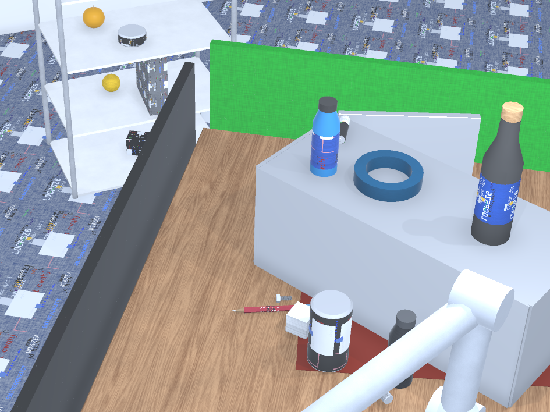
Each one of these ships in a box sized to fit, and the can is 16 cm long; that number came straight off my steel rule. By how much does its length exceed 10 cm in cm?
6 cm
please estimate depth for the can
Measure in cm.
approximately 212 cm
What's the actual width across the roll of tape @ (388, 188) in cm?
approximately 14 cm
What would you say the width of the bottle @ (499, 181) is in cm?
approximately 7 cm
